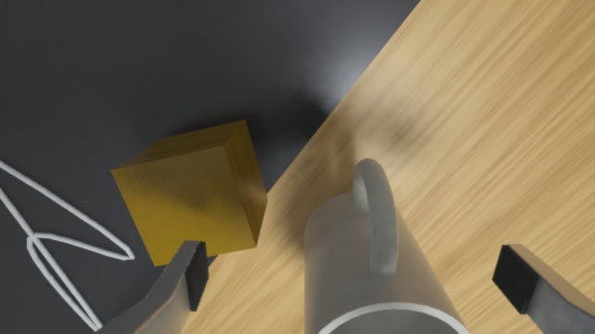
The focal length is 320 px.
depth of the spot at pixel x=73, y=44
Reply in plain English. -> Approximately 17 centimeters.
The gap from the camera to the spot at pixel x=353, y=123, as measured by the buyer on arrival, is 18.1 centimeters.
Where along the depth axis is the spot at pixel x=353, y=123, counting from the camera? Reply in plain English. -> The answer is 18.1 centimeters.
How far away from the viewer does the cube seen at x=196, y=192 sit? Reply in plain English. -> The camera is 14.1 centimeters from the cube seen at x=196, y=192.
